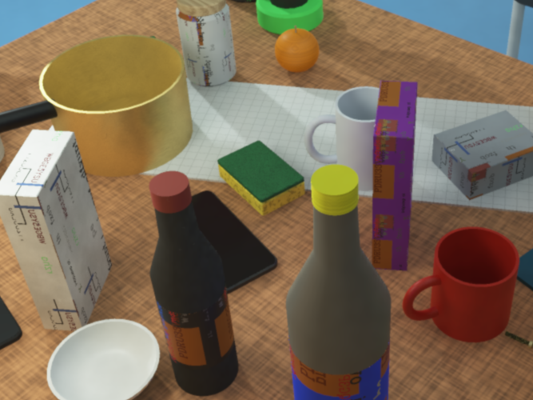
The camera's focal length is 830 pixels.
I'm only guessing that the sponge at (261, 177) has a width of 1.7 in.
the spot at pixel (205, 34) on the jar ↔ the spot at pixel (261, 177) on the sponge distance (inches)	9.5
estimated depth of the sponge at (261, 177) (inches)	37.3
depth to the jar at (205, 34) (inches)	42.3
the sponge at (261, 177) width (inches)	2.6
